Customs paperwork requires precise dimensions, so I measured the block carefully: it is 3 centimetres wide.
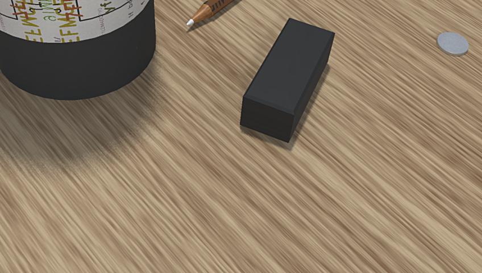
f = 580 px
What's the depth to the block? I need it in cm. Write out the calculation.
Physical size: about 3.0 cm (from the question)
Opposite edges: (261, 66), (313, 91)
Size in the image = sqrt((313 - 261)^2 + (91 - 66)^2) = 58 px
Depth = focal length * physical size / size in the image = 580 * 3.0 / 58 = 30.0 cm
